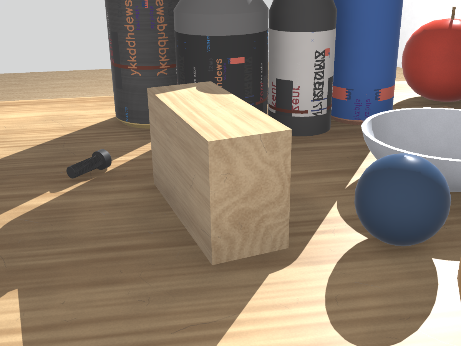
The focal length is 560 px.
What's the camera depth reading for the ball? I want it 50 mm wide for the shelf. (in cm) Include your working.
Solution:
Real size ≈ 4.1 cm
Opposite edges: (354, 199), (450, 199)
Apparent size = 450 − 354 = 96 px
Depth = focal length × real size ÷ apparent size = 560 × 4.1 ÷ 96 = 23.9 cm
